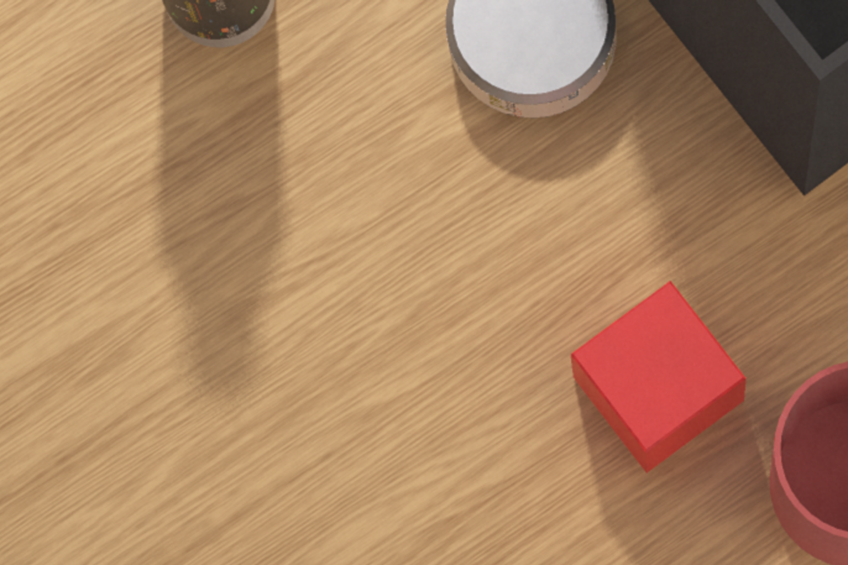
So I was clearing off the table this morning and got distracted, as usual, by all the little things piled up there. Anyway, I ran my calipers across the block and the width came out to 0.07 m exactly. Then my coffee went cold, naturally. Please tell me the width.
0.07 m
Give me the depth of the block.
2.04 m
